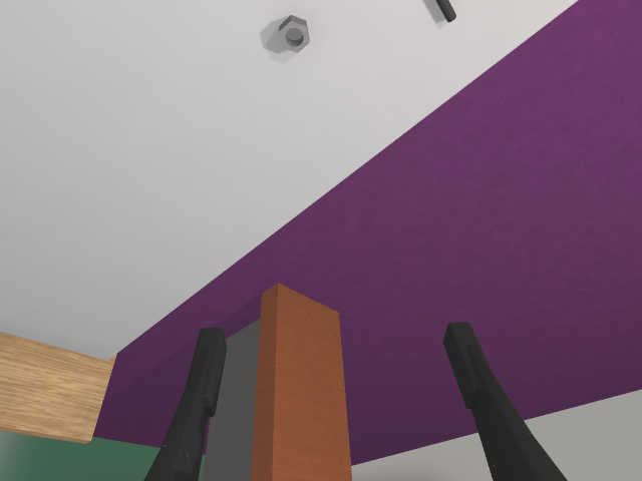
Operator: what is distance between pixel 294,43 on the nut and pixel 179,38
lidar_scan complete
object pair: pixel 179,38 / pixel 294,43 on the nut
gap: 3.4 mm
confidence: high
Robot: About 82 mm, going by the photo. Is 3.4 mm a typo?
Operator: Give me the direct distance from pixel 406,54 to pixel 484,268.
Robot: 1927 mm
